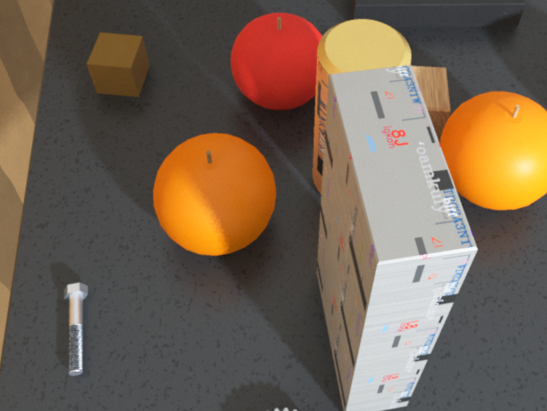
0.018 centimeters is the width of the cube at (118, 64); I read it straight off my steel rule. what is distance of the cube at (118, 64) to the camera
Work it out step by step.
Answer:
0.018 centimeters can't be right, so I'll go by the picture.
Physical size ≈ 4.8 cm
Edge pixels: (88, 61), (148, 67)
Size in pixels = √((148 - 88)² + (67 - 61)²) = 60 px
Focal length ≈ 670 px
Depth = focal length × physical size / size in pixels = 670 × 4.8 / 60 = 53.6 cm
